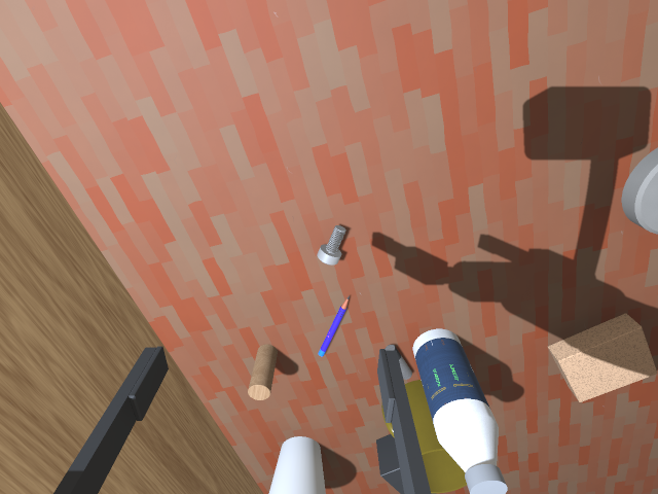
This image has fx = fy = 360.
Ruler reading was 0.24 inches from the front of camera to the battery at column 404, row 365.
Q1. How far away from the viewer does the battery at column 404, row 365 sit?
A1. 0.24 inches can't be right. It looks like about 17.2 inches.

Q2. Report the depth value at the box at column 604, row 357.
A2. 16.2 inches.

